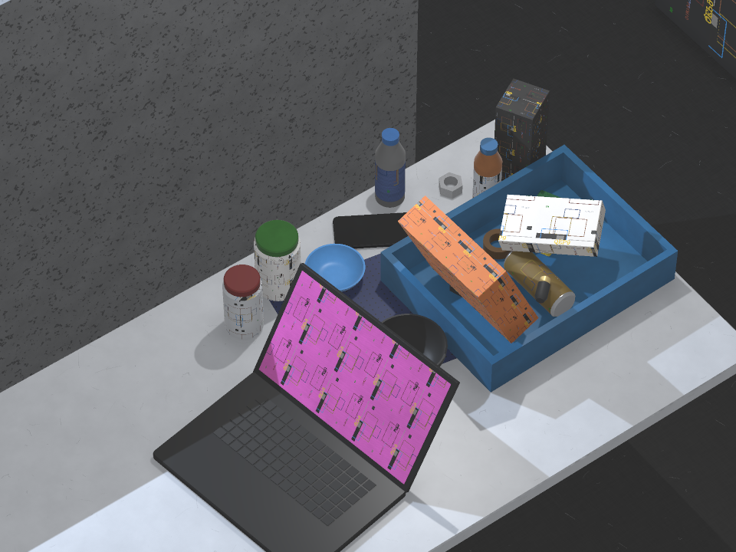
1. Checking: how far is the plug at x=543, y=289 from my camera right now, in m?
5.17
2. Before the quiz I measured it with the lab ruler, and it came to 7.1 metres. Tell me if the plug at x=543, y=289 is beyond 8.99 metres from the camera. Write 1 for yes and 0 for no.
0
